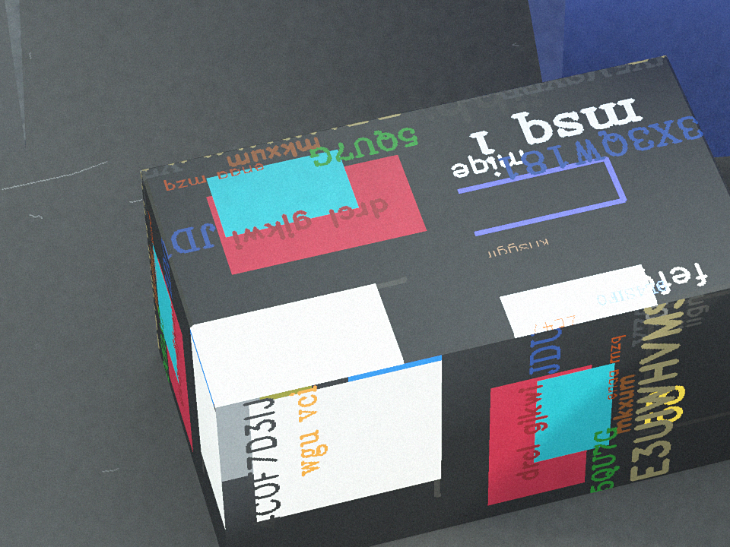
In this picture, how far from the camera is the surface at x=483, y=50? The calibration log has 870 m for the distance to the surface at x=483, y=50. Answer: Roughly 872 mm. The 870 m figure must have the wrong number or unit.
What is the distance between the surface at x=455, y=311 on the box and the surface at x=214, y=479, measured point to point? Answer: about 69 mm
